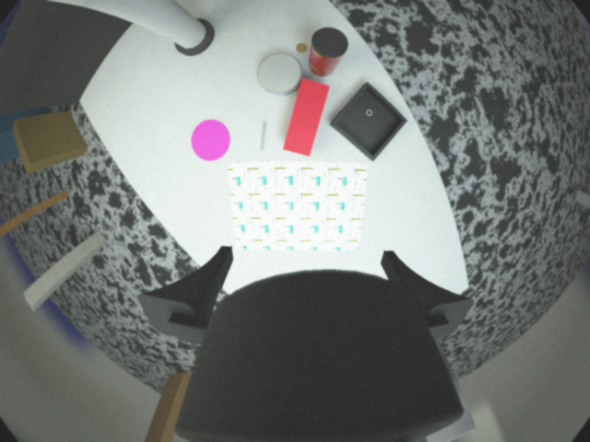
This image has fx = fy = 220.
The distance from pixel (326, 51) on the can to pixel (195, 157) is 34.1 cm.
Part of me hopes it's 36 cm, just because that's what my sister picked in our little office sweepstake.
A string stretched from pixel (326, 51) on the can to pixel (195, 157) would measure 34.1 cm.
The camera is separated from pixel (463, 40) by 68.8 cm.
